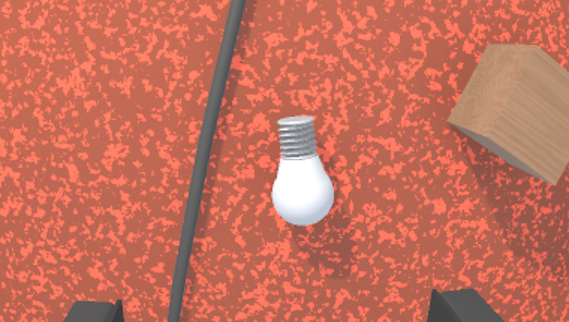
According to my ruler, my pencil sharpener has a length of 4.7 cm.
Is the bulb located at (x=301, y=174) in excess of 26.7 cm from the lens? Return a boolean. False
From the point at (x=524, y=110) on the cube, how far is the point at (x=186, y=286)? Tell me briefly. Straight line: 18.6 cm.
